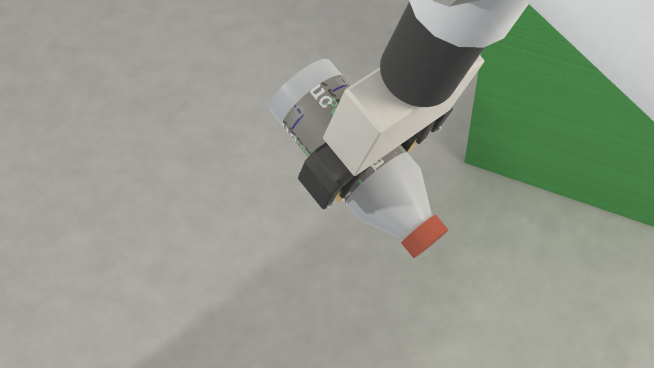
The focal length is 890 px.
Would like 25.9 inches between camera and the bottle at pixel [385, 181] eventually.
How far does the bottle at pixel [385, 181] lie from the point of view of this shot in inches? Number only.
22.5

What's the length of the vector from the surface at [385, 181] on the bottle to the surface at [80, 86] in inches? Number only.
70.6

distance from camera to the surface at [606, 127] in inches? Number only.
70.1

